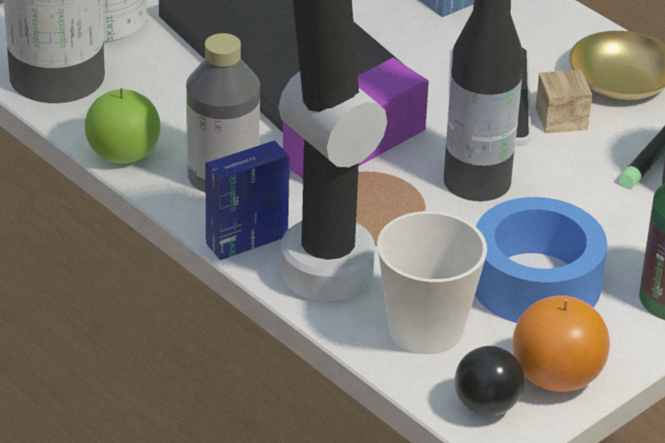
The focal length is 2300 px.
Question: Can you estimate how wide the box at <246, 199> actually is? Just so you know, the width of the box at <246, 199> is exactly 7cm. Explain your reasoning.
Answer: True size = 7.0 cm, as given
No estimate is needed, so the answer is 7.0 cm.
